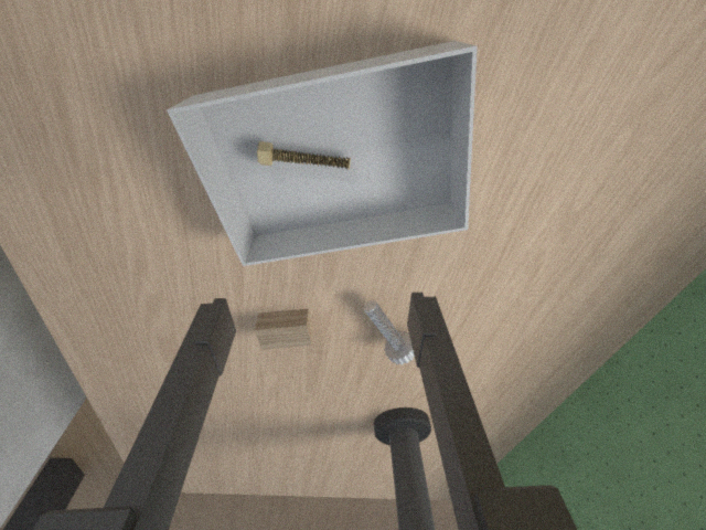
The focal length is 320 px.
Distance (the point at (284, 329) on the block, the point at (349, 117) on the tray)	22 centimeters.
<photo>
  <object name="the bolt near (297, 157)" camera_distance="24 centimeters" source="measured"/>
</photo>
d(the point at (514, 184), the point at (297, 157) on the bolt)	18 centimeters.
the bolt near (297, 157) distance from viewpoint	24 centimeters.
